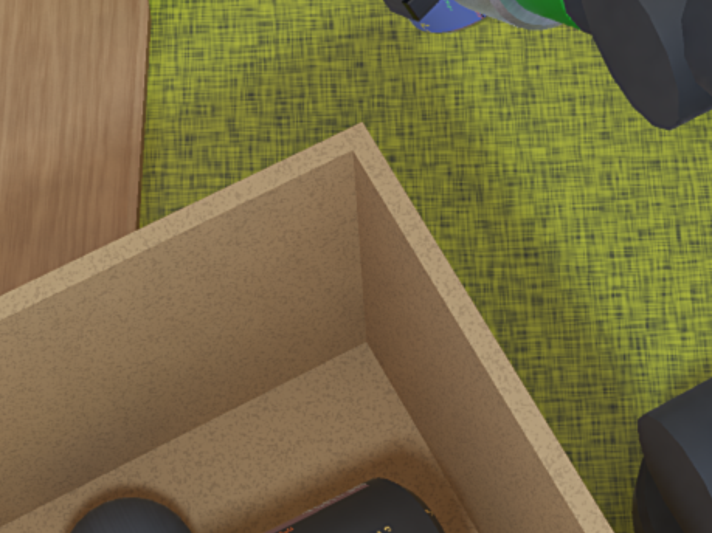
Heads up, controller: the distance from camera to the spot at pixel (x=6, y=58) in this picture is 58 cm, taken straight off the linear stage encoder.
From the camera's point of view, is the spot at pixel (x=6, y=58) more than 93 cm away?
no

